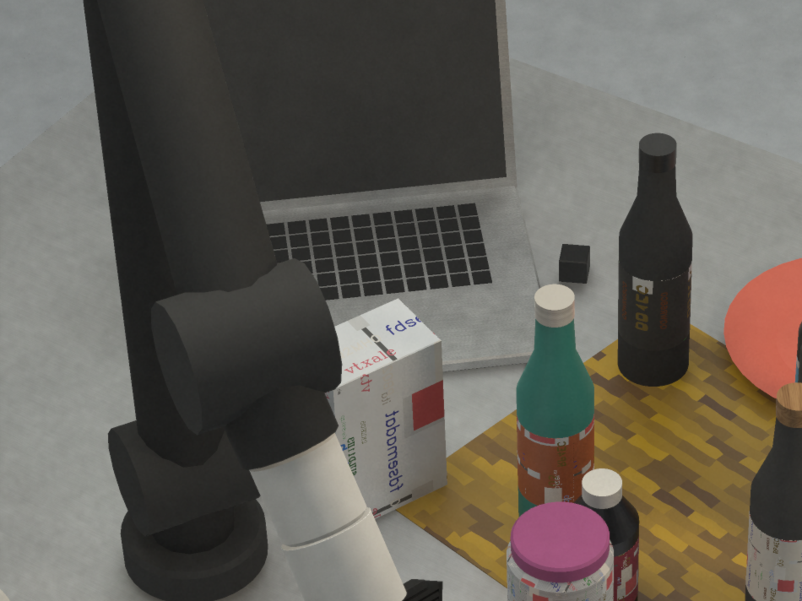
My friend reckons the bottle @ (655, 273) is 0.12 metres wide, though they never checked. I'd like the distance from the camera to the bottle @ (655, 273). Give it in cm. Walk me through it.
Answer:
Actual span ≈ 5.9 cm
Opposite edges: (619, 259), (692, 260)
Span in pixels = √((692 − 619)² + (260 − 259)²) = 73 px
Focal length ≈ 2990 px
Distance = focal length × actual span / span in pixels = 2990 × 5.9 / 73 = 241.7 cm
